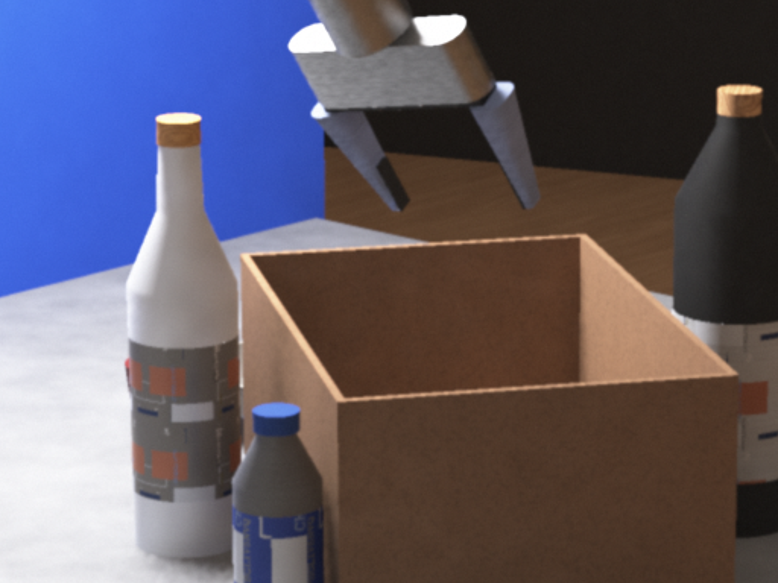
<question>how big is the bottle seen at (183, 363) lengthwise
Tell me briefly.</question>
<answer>About 0.31 meters.</answer>
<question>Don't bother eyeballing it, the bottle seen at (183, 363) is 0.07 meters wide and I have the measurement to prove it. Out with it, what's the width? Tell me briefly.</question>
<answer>From what you told me, 0.07 meters.</answer>
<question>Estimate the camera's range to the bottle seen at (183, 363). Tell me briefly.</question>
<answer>2.12 meters from the camera.</answer>
